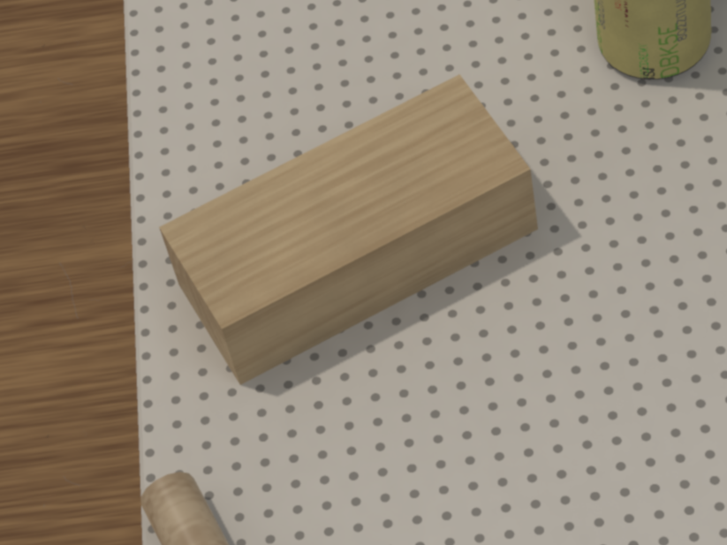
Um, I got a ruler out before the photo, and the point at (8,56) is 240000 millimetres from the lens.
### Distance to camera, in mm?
That 240000 millimetres doesn't fit this picture. I'd estimate 2179 millimetres.

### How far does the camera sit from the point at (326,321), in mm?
1097 millimetres

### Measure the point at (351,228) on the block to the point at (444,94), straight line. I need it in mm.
81 millimetres

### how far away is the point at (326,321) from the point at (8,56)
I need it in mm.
1141 millimetres

